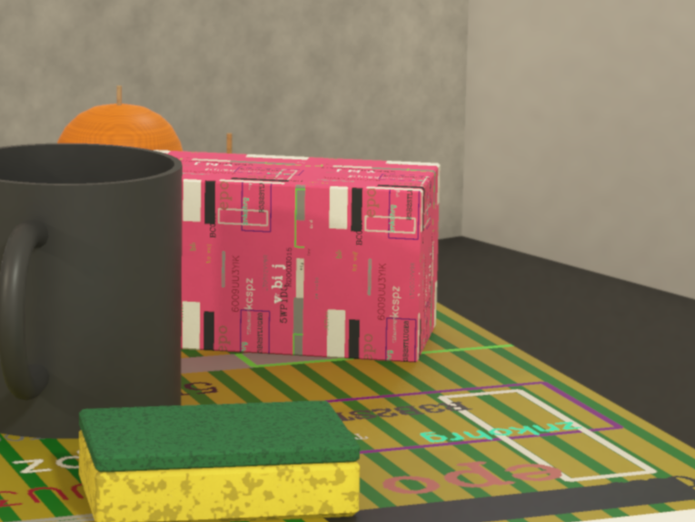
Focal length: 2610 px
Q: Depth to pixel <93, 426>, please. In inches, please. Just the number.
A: 35.7
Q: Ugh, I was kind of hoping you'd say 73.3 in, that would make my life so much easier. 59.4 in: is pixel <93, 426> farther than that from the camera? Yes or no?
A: No.
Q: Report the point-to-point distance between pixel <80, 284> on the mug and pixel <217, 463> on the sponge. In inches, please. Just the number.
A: 4.7
